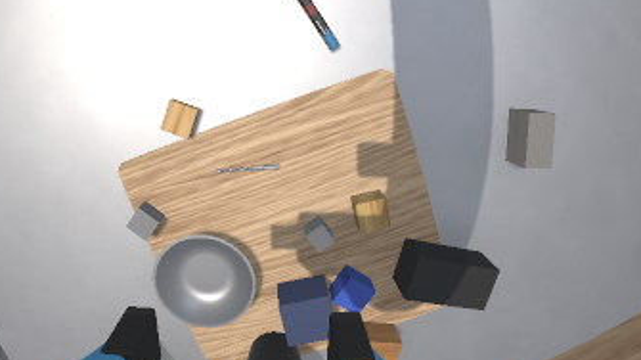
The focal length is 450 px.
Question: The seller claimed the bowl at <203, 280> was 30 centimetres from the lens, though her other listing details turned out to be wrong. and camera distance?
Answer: 41.9 centimetres

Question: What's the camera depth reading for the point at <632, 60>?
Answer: 41.8 centimetres

